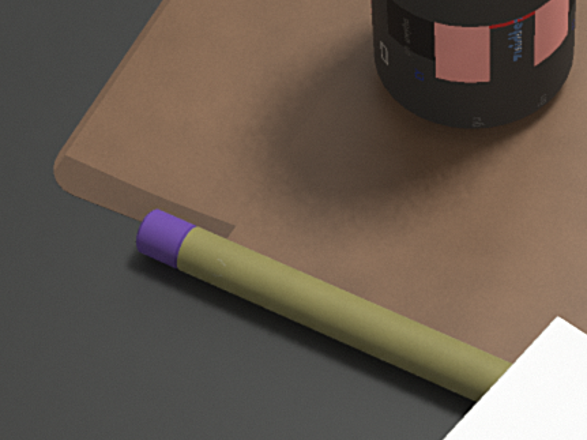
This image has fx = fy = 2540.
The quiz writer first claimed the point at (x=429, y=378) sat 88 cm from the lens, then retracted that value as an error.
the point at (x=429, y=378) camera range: 70.9 cm
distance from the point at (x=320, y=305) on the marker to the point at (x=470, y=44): 8.6 cm
